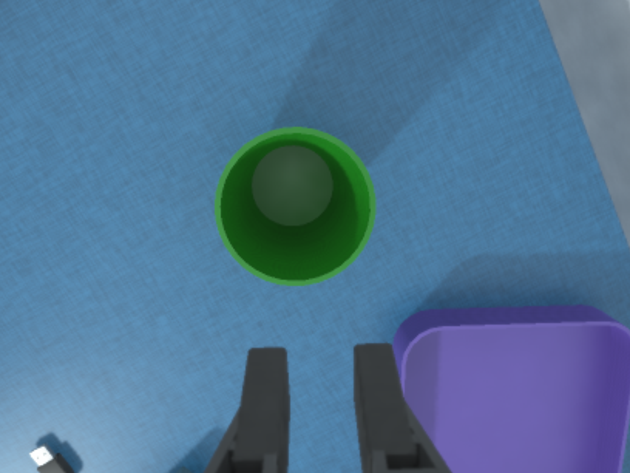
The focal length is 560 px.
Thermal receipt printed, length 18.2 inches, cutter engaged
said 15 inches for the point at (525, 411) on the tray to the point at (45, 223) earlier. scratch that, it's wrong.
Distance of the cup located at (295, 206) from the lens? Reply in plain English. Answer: The depth at the cup located at (295, 206) is 14.4 inches.
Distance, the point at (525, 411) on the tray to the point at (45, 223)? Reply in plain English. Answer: Going straight from the point at (525, 411) on the tray to the point at (45, 223) covers 14.2 inches.
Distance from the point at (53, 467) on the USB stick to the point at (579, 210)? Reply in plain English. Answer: The point at (53, 467) on the USB stick and the point at (579, 210) are 16 inches apart.
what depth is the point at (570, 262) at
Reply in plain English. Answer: The distance between the lens and the point at (570, 262) is 15.4 inches.
